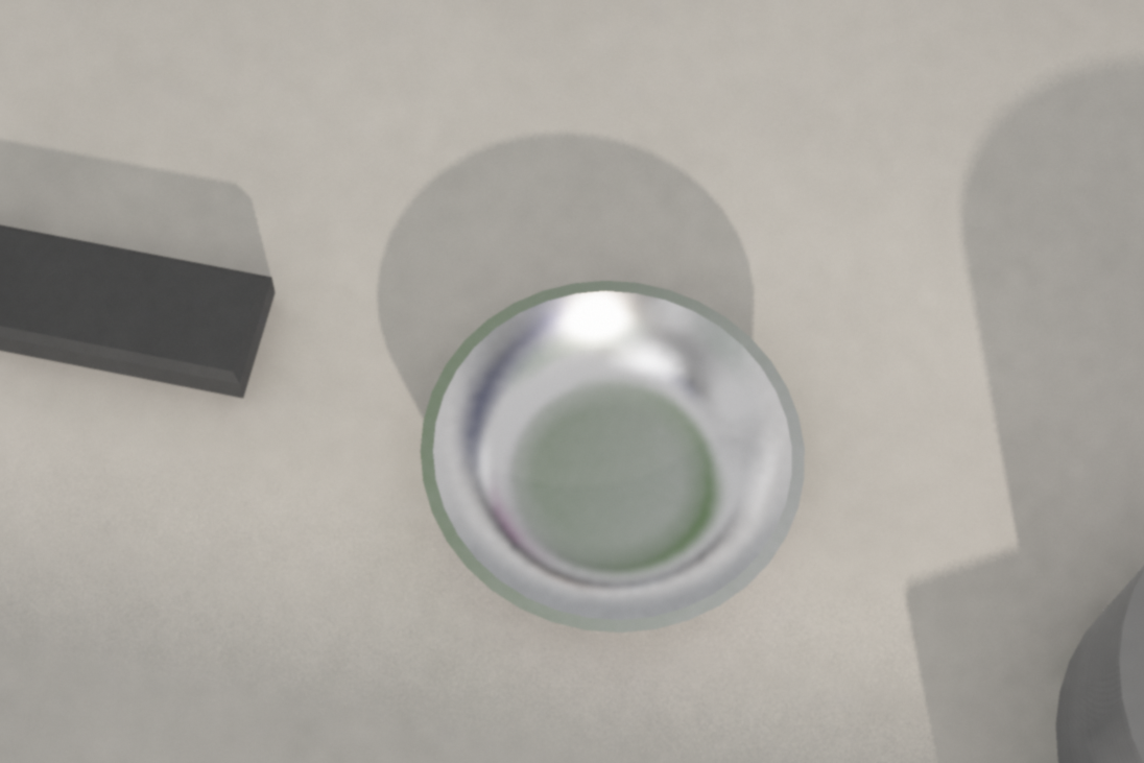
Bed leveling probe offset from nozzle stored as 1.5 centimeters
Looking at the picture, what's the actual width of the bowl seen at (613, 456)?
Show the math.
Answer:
Depth ~ 43.9 cm
Endpoints: (421, 456), (804, 456)
Size in pixels = 804 - 421 = 383 px
Focal length ~ 1900 px
Real size = depth * size in pixels / focal length = 43.9 * 383 / 1900 = 8.8 cm
